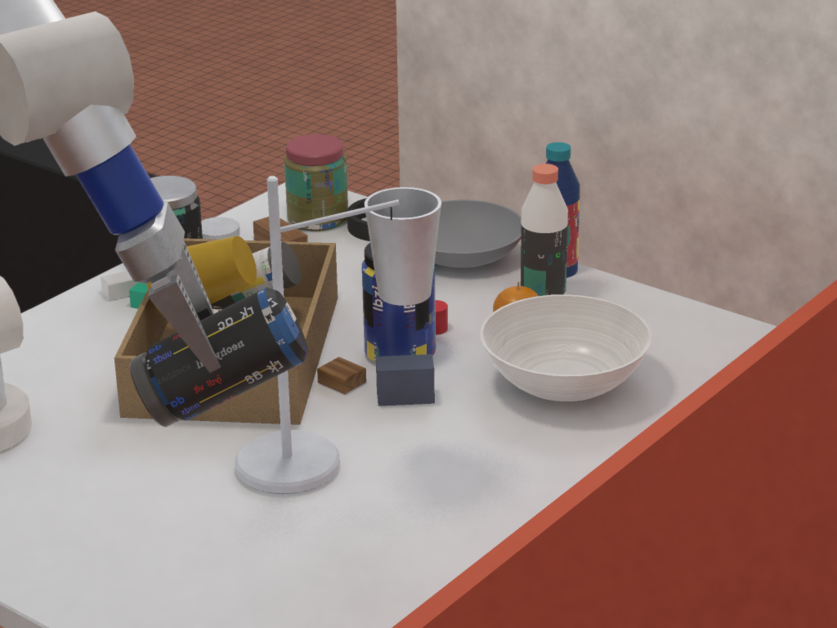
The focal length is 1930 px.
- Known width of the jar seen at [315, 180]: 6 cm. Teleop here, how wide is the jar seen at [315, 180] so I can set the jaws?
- 6 cm
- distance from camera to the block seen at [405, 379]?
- 160 cm
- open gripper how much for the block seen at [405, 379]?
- 5 cm
